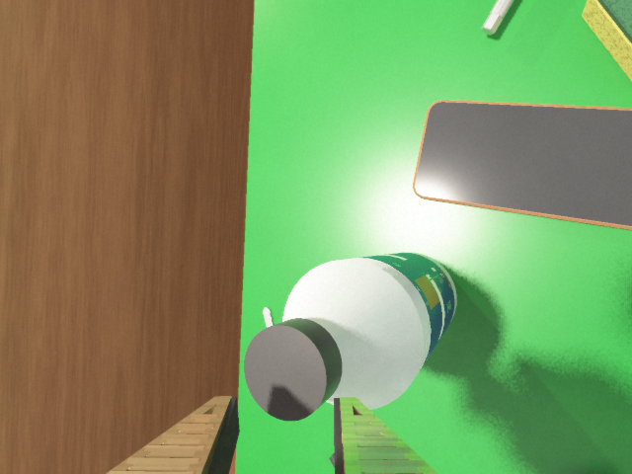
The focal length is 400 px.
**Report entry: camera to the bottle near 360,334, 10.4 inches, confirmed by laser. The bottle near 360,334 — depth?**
It's 10.4 inches away.

